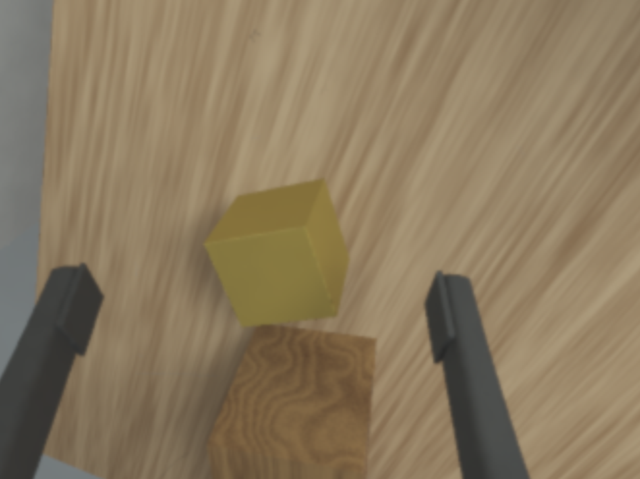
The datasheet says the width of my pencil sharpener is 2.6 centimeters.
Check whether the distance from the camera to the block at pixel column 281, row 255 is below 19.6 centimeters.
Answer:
Yes.
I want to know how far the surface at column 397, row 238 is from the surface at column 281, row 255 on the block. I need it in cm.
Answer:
4.9
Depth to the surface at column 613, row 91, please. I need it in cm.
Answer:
14.1
